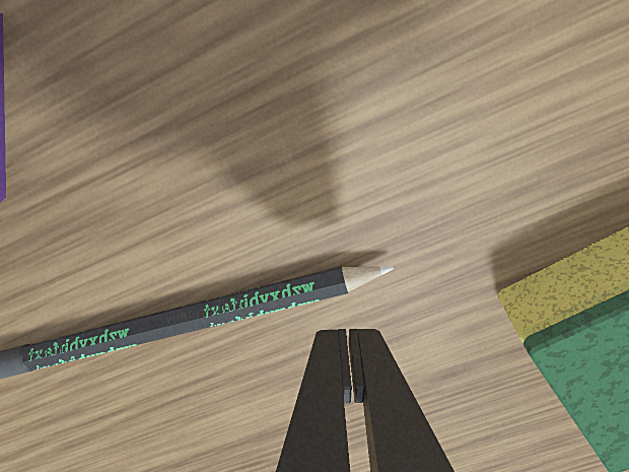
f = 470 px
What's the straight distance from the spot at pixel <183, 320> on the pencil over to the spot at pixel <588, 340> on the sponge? 12.2cm
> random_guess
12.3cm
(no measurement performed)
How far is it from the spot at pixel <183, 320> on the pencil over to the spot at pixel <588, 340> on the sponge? 12.2cm
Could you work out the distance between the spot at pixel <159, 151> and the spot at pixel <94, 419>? 12.6cm
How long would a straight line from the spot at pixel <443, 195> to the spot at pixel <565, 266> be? 4.8cm
